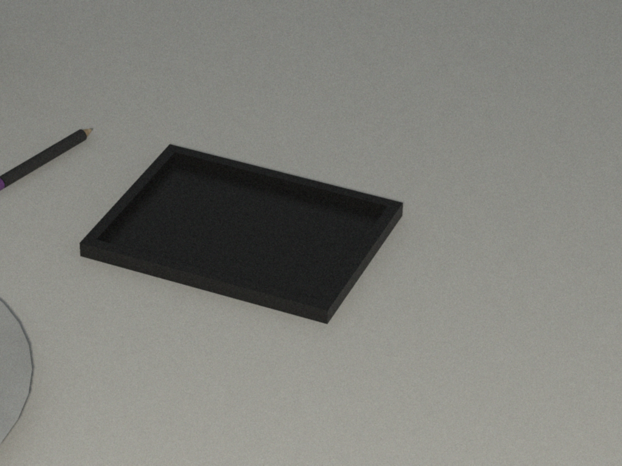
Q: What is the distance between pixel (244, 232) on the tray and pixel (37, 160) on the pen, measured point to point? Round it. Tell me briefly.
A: About 16 cm.
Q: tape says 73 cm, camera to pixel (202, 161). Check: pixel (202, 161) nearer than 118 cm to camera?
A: yes
